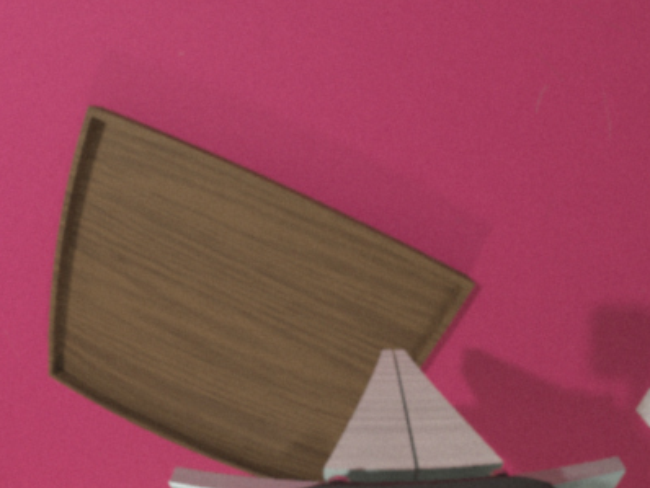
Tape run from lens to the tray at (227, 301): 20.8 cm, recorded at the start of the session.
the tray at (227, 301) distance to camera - 20.8 cm.
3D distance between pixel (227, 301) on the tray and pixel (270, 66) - 12.6 cm.
